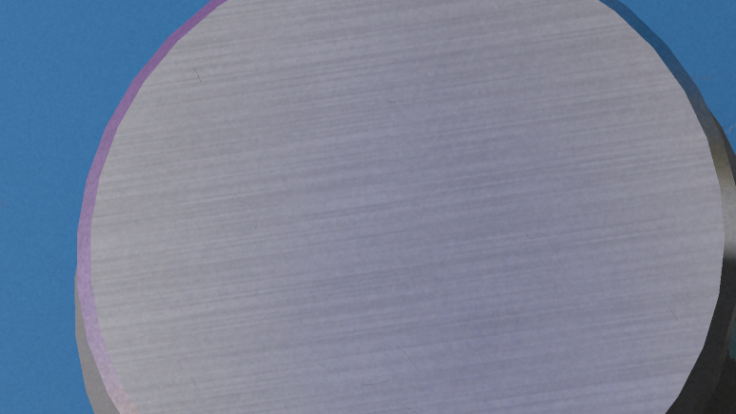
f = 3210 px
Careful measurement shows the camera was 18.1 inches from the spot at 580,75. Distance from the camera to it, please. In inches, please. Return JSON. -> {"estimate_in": 18.1}
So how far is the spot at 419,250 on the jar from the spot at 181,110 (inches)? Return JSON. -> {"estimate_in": 1.6}
